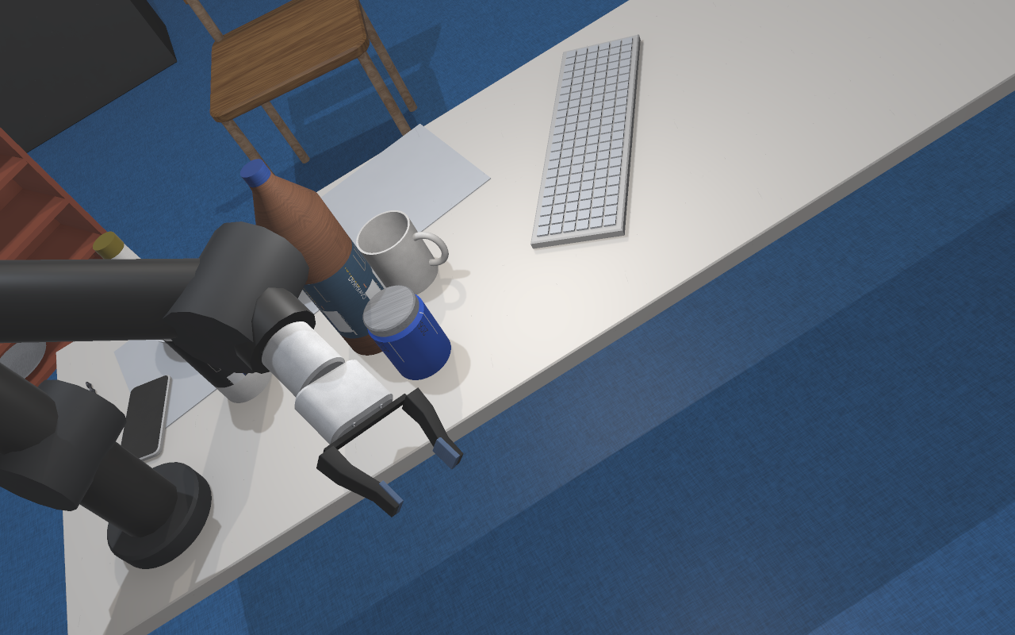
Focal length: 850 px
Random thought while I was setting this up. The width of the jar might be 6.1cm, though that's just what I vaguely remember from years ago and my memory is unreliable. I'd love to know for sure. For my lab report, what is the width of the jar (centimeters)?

7.4cm

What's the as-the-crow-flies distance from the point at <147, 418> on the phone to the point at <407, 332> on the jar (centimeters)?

46.9cm

